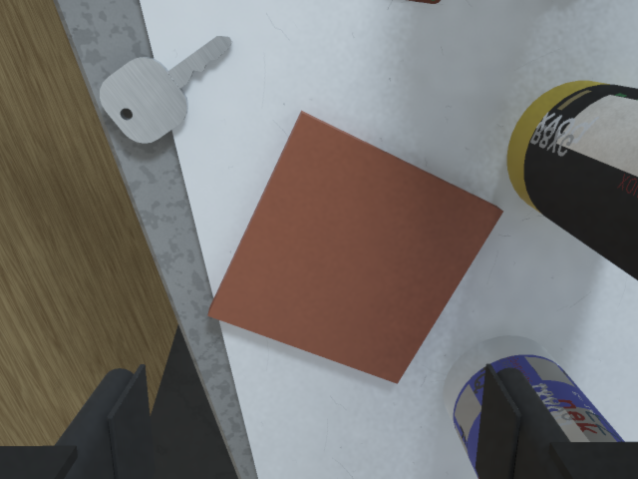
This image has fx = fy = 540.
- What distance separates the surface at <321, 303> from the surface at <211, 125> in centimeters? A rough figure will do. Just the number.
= 8
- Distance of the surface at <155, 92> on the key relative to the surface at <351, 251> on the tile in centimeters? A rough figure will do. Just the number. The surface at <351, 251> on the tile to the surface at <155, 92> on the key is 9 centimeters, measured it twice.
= 9
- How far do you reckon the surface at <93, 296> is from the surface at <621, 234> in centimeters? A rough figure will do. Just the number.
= 79
